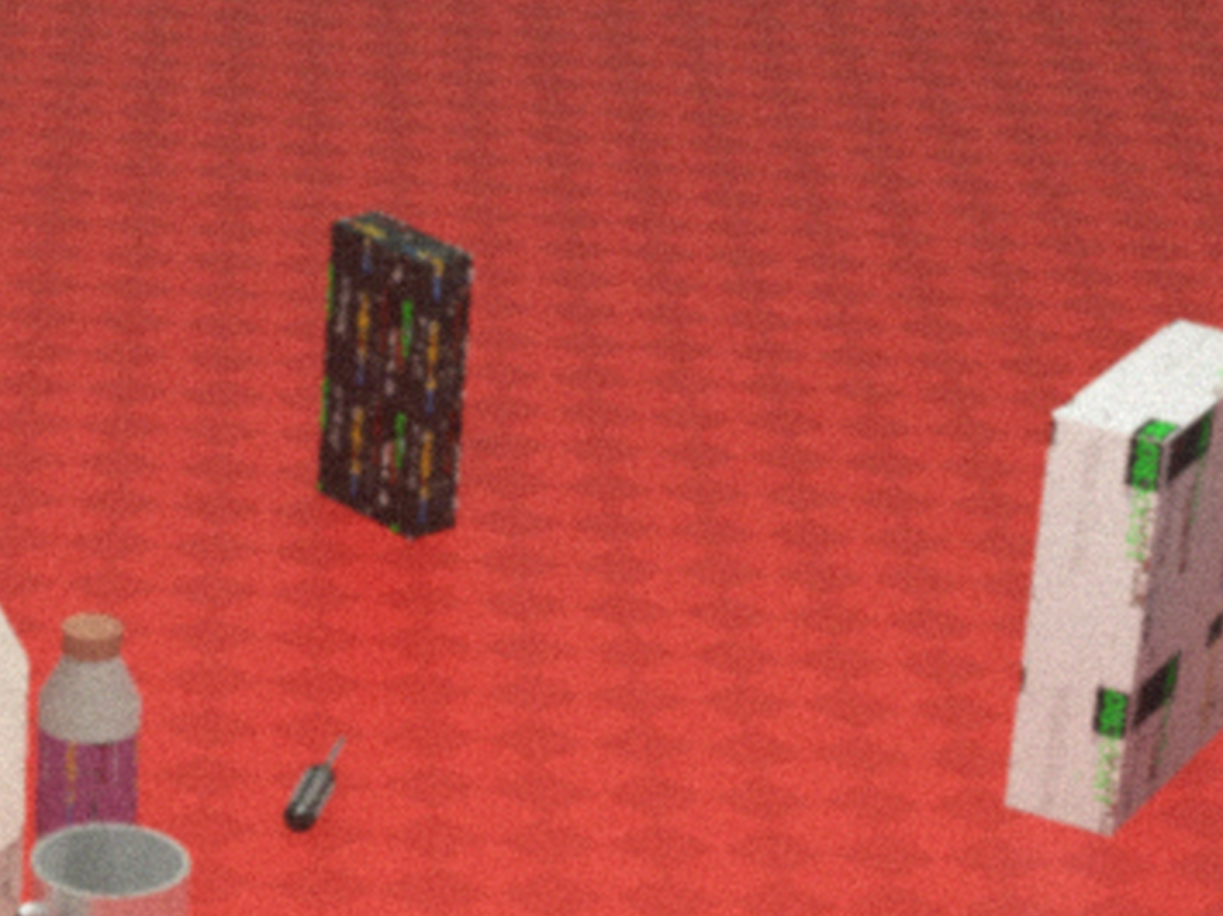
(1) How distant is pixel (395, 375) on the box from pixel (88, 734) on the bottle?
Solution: about 0.48 m
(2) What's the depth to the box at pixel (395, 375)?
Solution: about 2.83 m
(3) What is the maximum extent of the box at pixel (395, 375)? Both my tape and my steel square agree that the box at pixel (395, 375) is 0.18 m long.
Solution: 0.18 m
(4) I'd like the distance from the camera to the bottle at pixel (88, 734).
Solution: about 2.4 m
